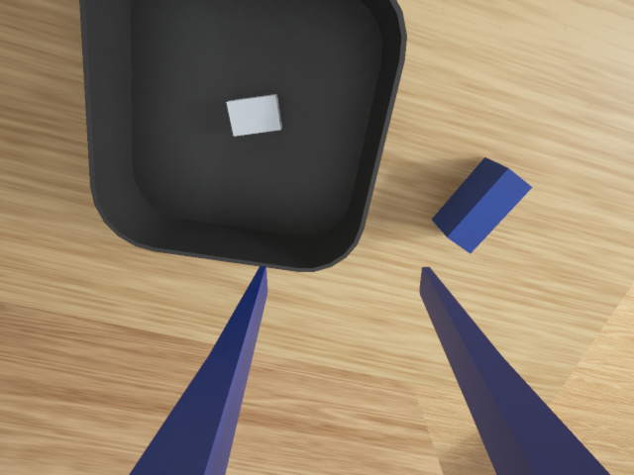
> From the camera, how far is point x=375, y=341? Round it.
Roughly 44 cm
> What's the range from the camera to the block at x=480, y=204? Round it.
Roughly 33 cm
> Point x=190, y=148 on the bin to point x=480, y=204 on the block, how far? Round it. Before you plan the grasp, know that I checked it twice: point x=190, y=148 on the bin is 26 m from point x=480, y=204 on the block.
26 m can't be right. It looks like about 26 cm.
